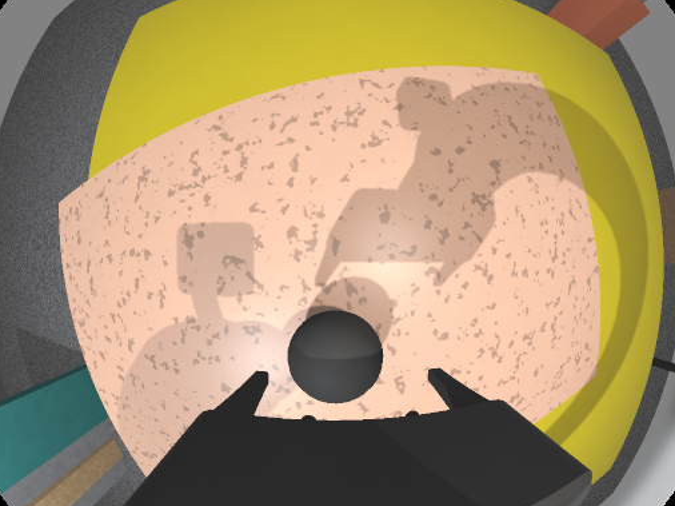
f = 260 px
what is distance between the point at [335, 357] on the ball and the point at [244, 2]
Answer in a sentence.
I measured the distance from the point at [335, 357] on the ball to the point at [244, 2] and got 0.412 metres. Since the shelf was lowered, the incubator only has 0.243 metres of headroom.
It comes to 0.412 metres.
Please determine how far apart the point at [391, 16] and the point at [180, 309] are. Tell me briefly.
0.391 metres
